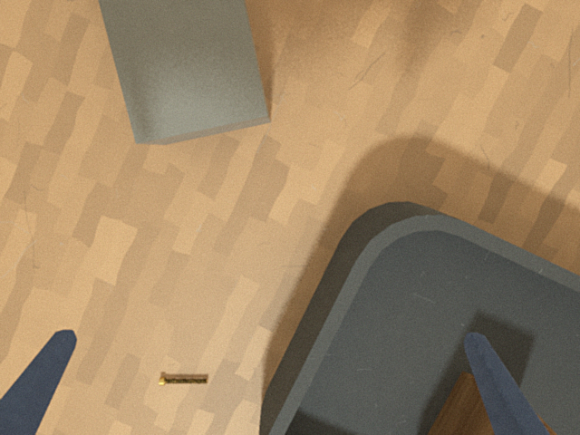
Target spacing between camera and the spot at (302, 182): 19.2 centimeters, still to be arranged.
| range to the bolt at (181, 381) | 23.4 centimeters |
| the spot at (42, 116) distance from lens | 21.4 centimeters |
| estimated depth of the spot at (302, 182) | 22.1 centimeters |
